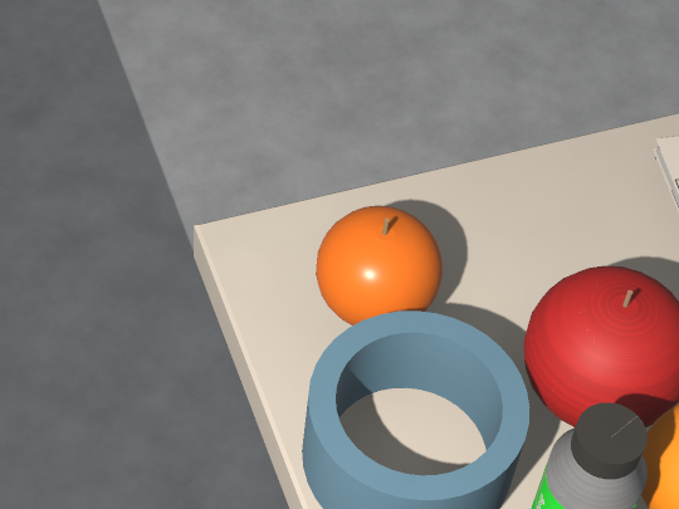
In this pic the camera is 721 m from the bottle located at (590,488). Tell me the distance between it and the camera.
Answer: That 721 m doesn't fit this picture. I'd estimate 721 millimetres.
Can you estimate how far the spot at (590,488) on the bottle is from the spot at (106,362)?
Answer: approximately 1105 millimetres
